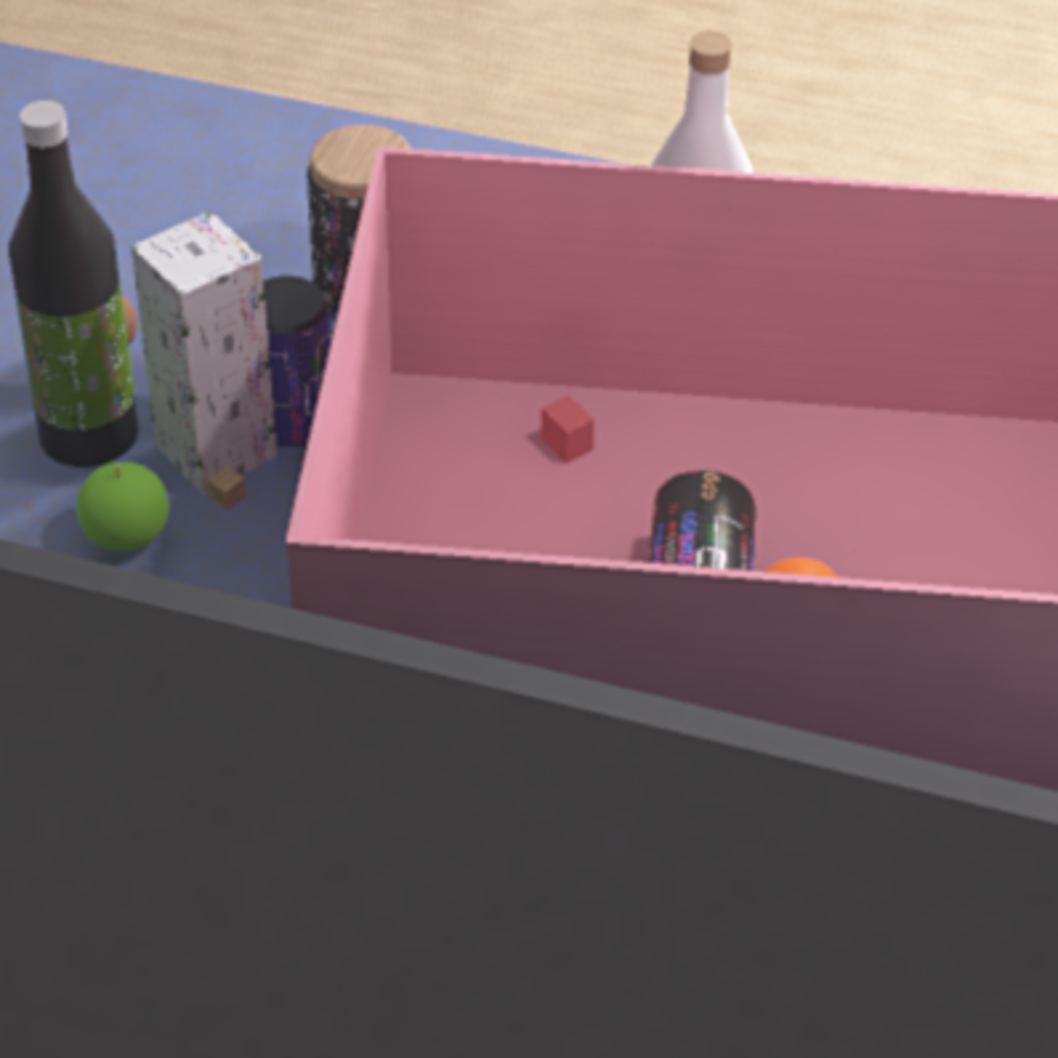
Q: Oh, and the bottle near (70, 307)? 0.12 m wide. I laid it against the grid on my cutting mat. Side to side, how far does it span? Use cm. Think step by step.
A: Physical span ≈ 12.0 cm (from the question)
So the width is 12.0 cm.
